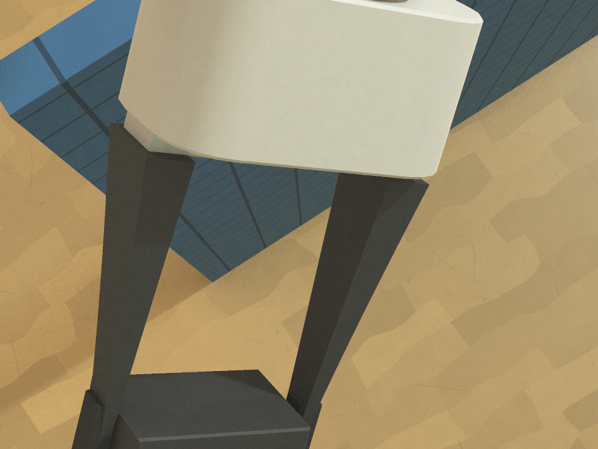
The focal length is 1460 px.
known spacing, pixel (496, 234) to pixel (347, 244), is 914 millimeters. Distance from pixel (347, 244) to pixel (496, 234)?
914 millimeters
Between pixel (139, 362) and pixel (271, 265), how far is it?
142 millimeters
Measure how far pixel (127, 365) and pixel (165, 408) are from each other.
21 millimeters
